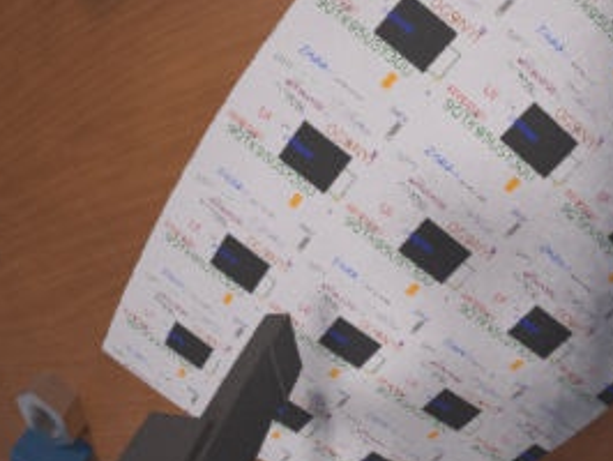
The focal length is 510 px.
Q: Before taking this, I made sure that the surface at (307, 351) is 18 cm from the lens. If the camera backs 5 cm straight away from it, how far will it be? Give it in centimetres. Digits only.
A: 23
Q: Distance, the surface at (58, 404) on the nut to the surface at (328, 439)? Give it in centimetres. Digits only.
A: 13.1
